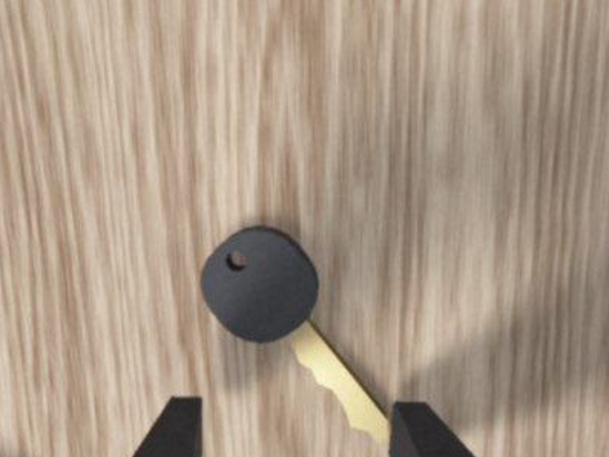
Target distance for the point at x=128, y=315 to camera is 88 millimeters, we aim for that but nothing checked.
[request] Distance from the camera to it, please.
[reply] 119 millimeters
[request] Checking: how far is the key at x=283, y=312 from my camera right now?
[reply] 110 millimeters
